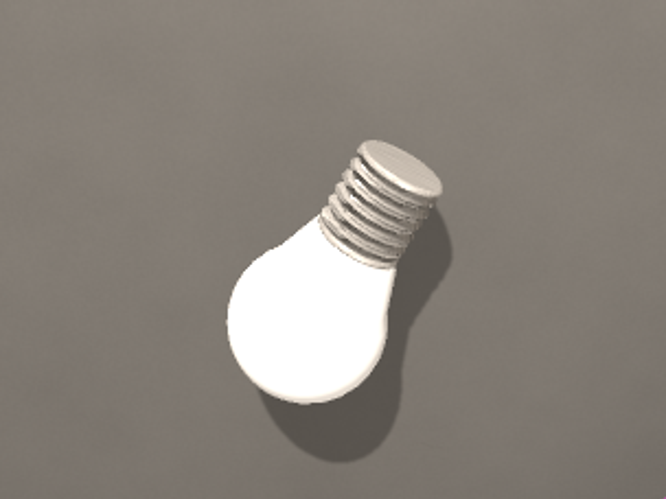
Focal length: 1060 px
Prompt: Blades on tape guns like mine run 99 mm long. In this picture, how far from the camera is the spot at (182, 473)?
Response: 233 mm.

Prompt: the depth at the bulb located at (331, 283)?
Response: 184 mm.

